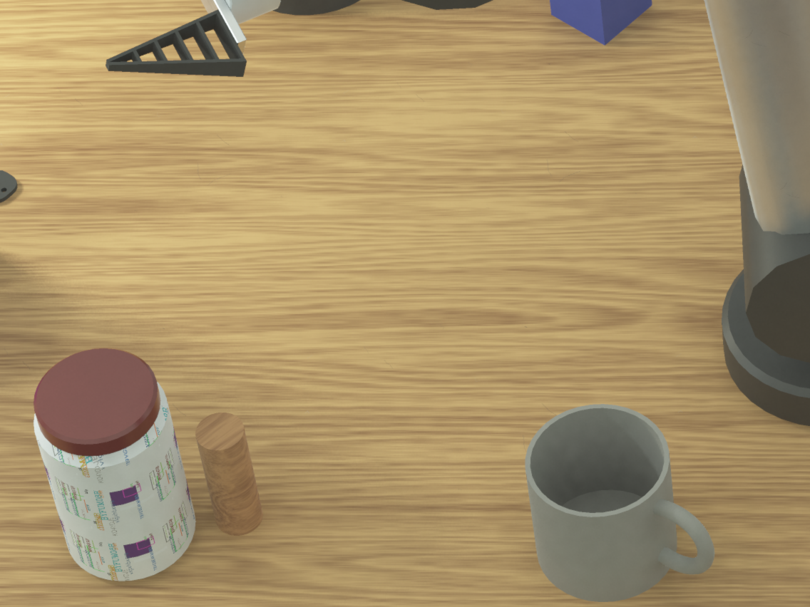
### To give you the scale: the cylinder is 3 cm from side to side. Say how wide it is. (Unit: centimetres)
You said it's 3 cm.

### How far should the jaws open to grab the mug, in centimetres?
9 cm

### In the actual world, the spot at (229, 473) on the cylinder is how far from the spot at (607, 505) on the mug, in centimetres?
I get 24 cm.

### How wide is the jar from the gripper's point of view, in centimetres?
8 cm wide.

